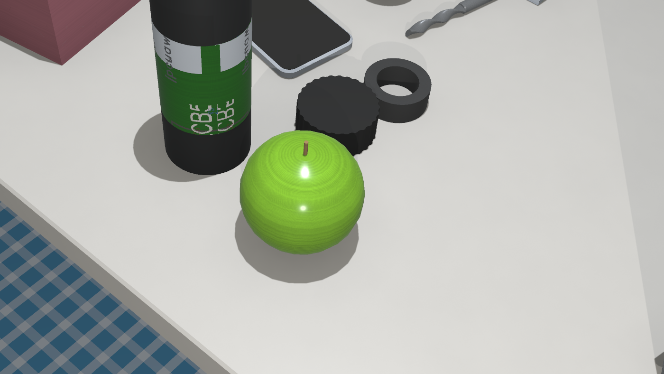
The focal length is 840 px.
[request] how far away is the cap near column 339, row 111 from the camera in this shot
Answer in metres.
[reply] around 0.591 m
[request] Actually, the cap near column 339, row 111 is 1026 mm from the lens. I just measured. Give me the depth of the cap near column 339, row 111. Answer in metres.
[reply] 1.026 m
